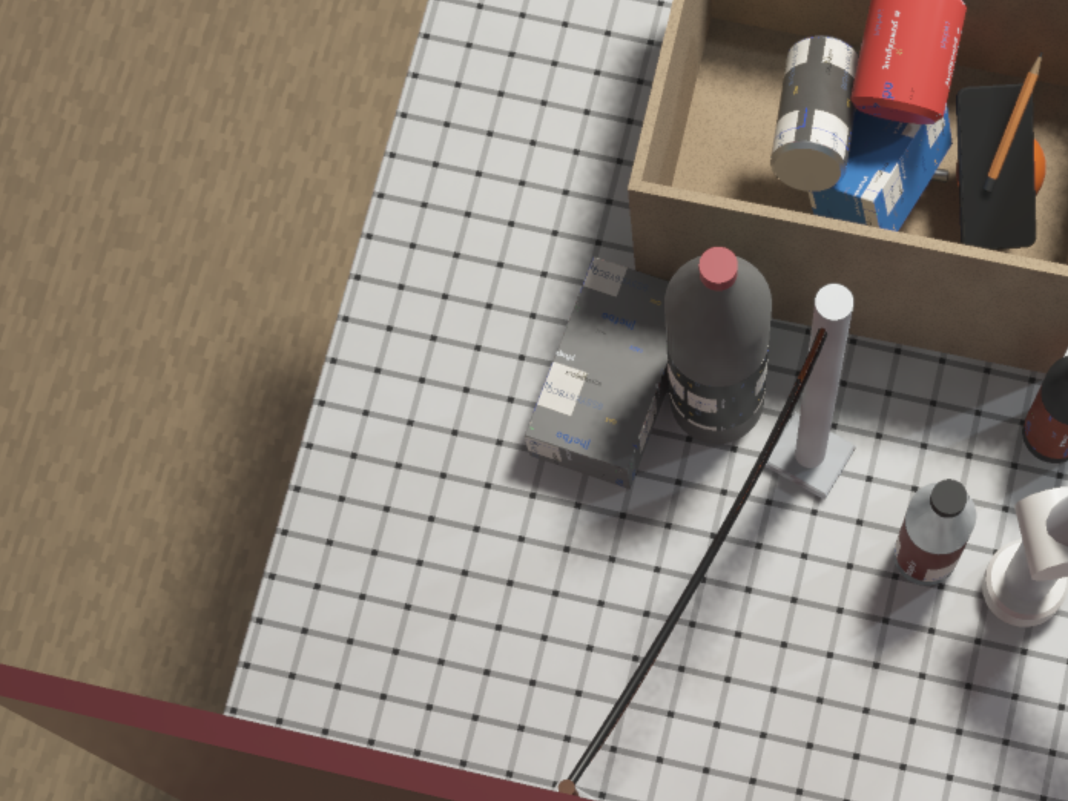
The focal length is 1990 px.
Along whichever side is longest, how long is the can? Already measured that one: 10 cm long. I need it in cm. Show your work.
Actual size ~ 10.0 cm (your figure)
There's nothing to calculate: the length is 10.0 cm.
